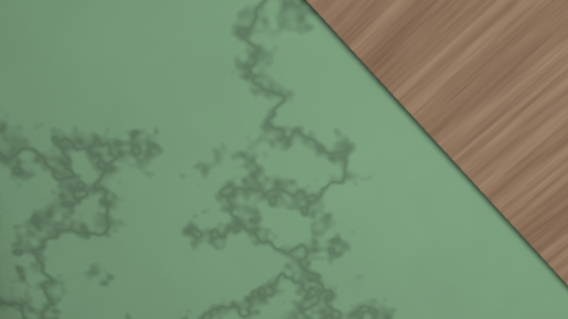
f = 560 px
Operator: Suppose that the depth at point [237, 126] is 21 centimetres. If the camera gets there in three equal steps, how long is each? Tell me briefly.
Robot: It works out to 7 centimetres.
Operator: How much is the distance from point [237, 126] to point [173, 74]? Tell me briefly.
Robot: Measured point to point, point [237, 126] and point [173, 74] are 3 centimetres apart.
